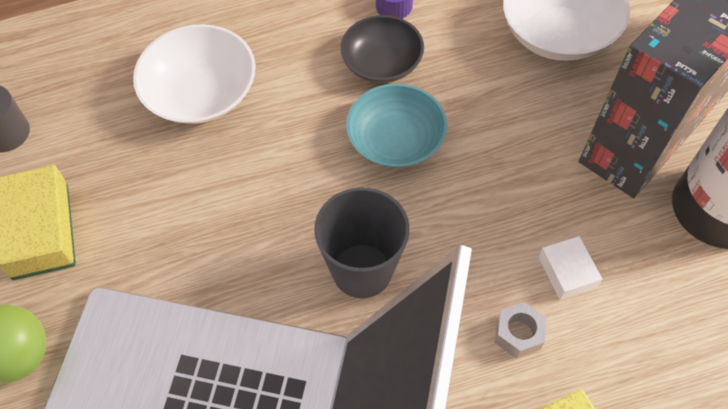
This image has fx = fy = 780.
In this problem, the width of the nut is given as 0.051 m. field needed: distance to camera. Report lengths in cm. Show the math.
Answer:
True size ≈ 5.1 cm, as given
Endpoints: (496, 328), (544, 331)
Apparent size = √((544 - 496)² + (331 - 328)²) = 48 px
Depth = focal length × true size / apparent size = 780 × 5.1 / 48 = 82.9 cm
